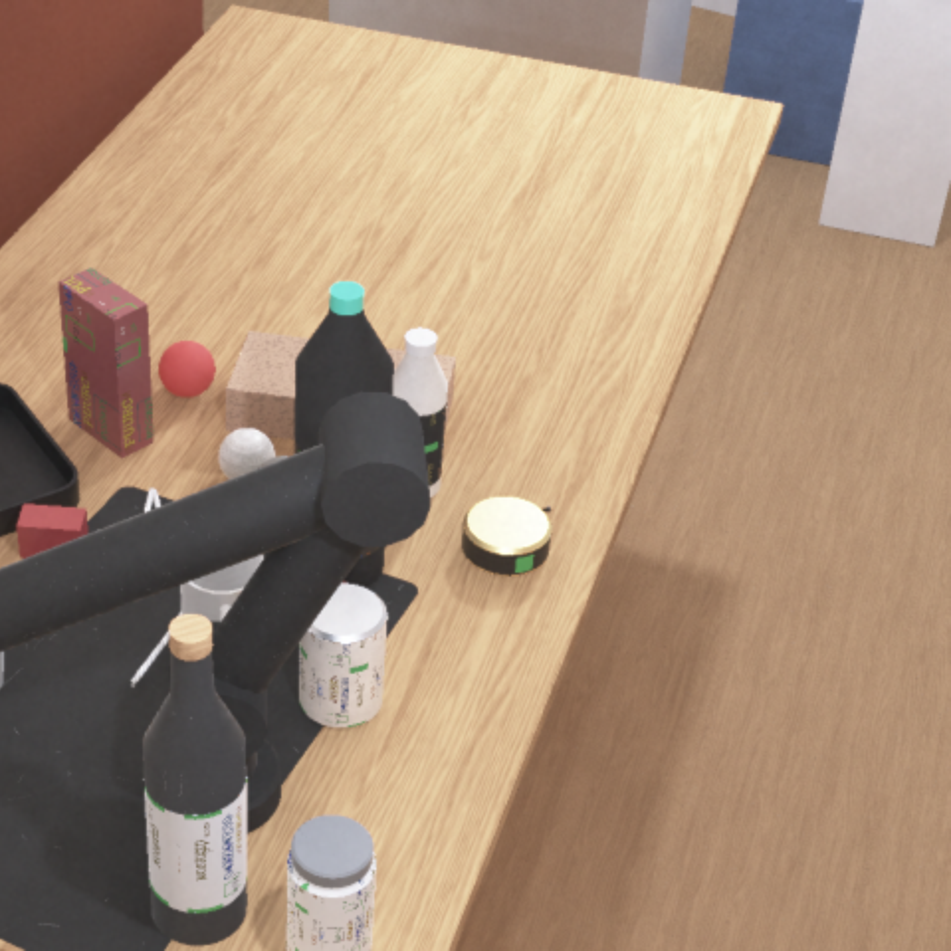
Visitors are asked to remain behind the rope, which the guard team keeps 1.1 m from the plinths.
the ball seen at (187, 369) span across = 0.06 m
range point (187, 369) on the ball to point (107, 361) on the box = 0.13 m
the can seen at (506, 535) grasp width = 0.08 m
